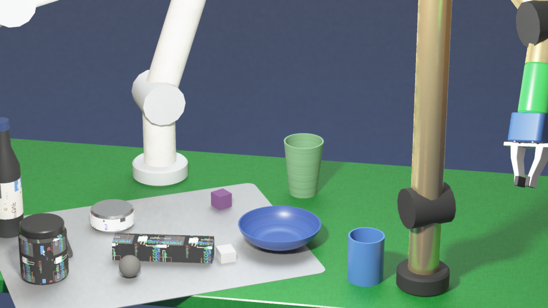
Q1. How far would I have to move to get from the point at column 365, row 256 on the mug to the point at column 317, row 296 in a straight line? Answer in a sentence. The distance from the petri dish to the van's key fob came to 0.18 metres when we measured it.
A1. The point at column 365, row 256 on the mug and the point at column 317, row 296 are 0.11 metres apart.

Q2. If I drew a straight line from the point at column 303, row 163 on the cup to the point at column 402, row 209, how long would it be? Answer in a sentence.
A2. The distance from the point at column 303, row 163 on the cup to the point at column 402, row 209 is 0.4 metres.

